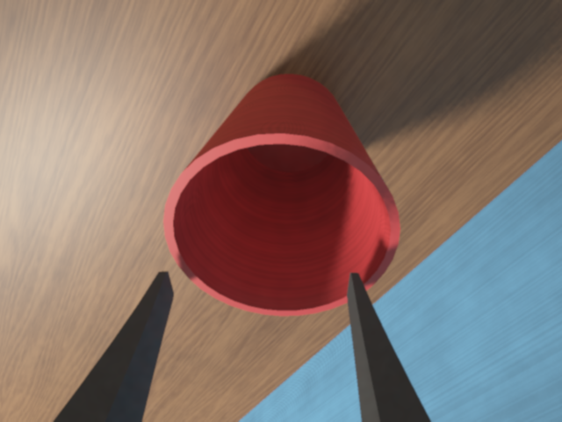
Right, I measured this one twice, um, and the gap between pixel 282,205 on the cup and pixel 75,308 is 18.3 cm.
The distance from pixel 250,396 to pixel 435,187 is 23.9 cm.
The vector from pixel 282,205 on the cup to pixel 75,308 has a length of 18.3 cm.
